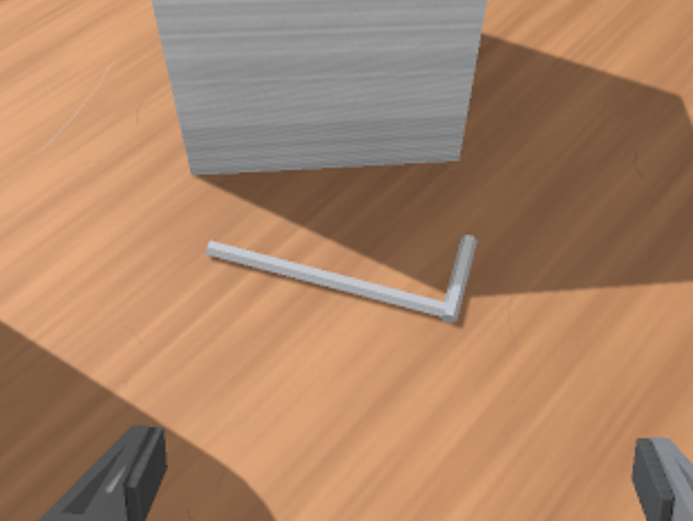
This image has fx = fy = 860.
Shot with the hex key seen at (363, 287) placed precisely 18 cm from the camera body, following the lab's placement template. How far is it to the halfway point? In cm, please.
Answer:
It works out to 9 cm.
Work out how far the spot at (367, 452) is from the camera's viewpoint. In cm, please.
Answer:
16.5 cm from the camera.
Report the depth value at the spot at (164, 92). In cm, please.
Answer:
21.3 cm from the camera.
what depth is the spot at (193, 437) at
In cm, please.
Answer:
That's 16.6 cm.
